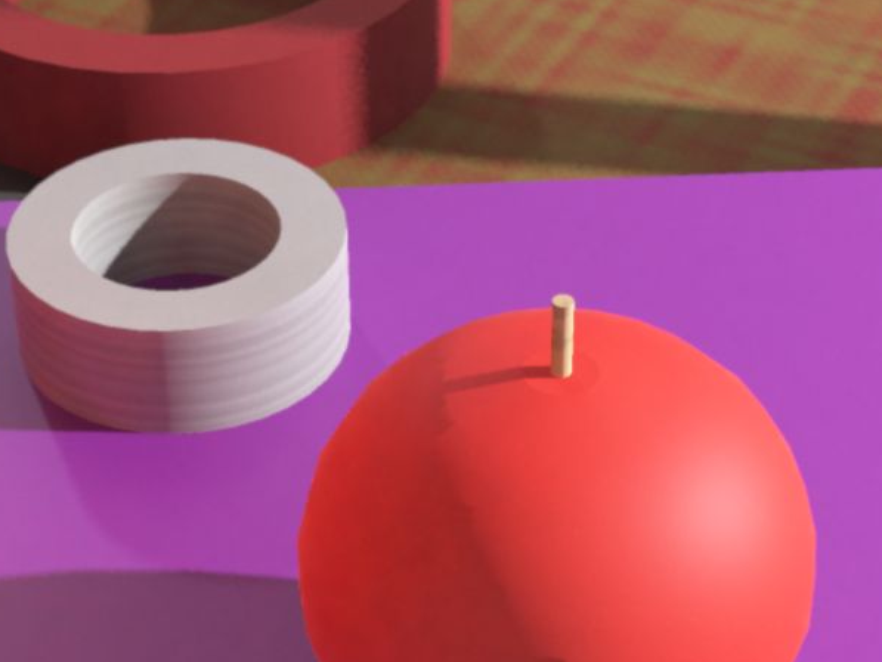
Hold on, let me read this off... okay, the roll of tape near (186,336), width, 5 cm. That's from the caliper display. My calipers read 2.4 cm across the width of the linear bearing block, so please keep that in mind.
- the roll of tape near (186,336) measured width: 5 cm
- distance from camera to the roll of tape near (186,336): 39.8 cm
